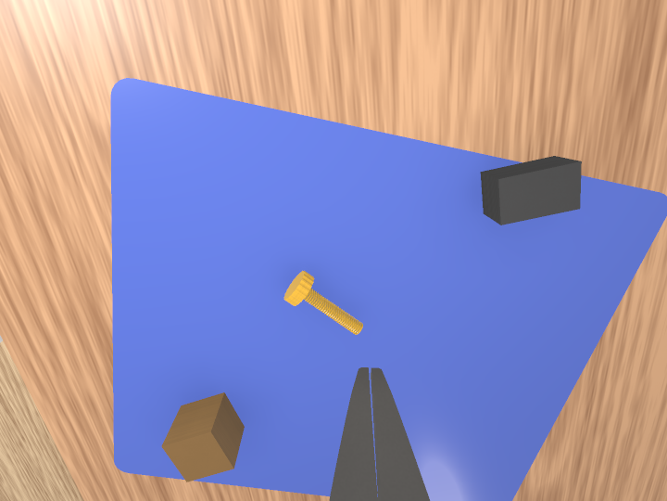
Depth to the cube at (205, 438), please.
about 0.211 metres
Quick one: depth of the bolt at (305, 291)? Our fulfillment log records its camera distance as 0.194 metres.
0.194 metres
